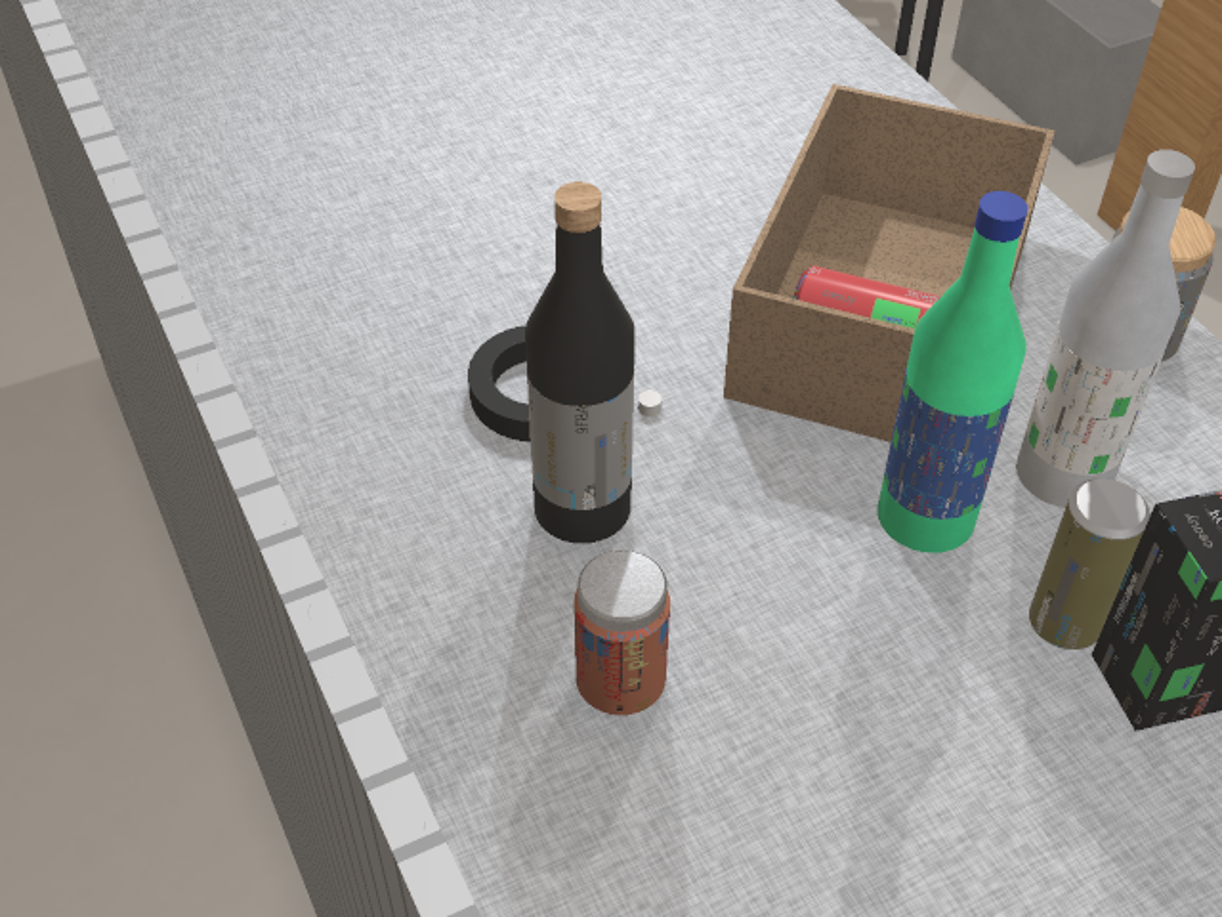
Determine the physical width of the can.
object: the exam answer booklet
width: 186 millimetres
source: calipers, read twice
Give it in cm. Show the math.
Distance ≈ 100.9 cm
Edge pixels: (1051, 548), (1122, 578)
Apparent span = √((1122 − 1051)² + (578 − 548)²) = 77 px
Focal length ≈ 1480 px
Physical span = distance × apparent span ÷ focal length = 100.9 × 77 ÷ 1480 = 5.2 cm
